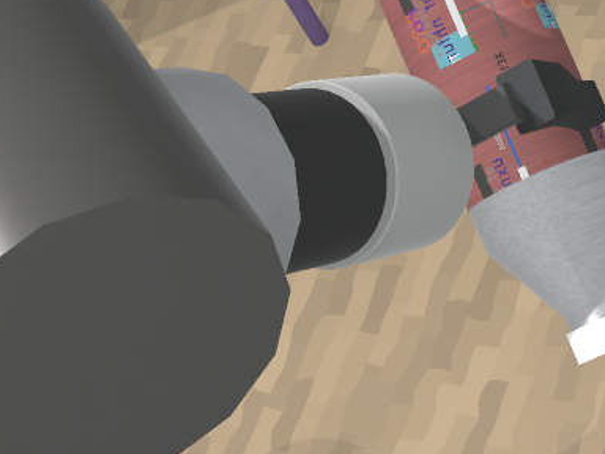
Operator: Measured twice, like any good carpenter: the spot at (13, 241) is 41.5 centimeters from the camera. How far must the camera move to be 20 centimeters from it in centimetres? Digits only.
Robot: 21.5
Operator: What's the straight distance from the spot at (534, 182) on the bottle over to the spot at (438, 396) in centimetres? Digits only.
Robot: 151.2
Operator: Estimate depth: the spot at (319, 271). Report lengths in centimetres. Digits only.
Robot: 234.5
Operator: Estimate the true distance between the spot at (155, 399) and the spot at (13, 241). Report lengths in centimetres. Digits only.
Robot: 7.5
